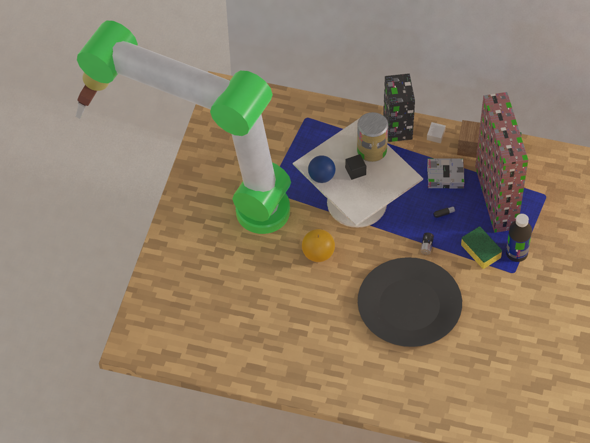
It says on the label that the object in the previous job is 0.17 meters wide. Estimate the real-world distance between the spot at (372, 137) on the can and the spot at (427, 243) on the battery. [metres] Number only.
0.3
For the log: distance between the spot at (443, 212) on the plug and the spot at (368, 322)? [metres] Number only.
0.4
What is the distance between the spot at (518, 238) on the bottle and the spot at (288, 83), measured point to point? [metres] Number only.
1
